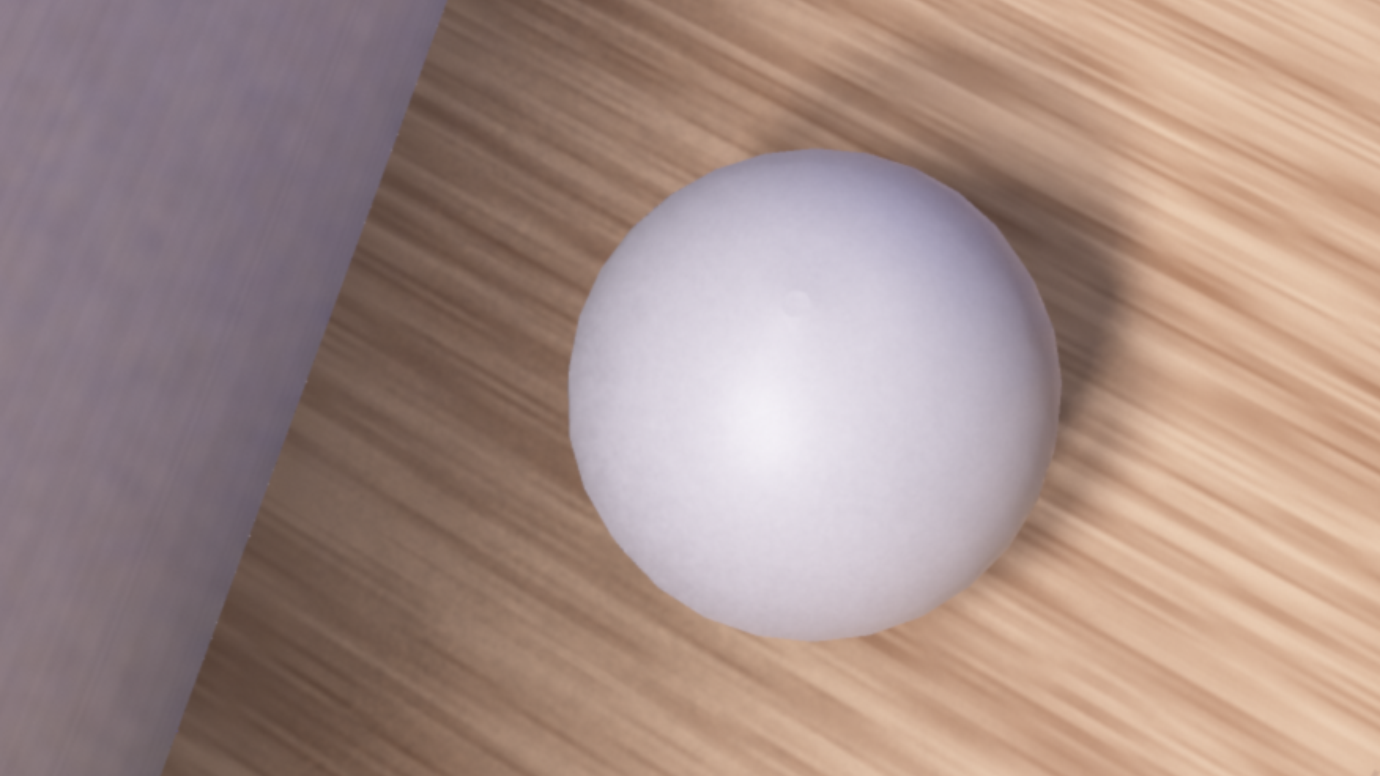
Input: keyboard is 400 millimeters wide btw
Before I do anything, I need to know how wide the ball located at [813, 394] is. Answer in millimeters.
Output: approx. 54 millimeters
